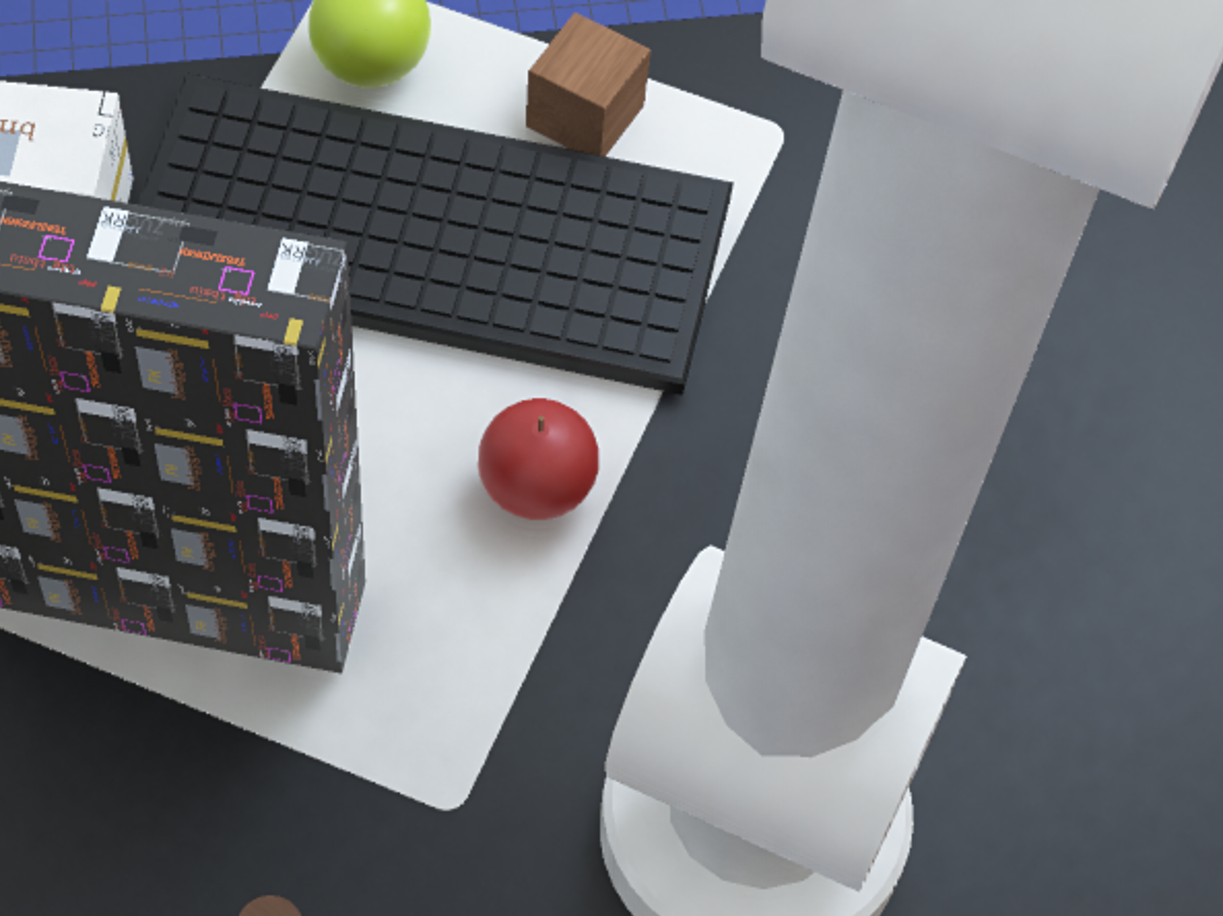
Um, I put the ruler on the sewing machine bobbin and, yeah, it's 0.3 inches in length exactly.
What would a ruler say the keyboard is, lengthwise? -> 11.8 inches
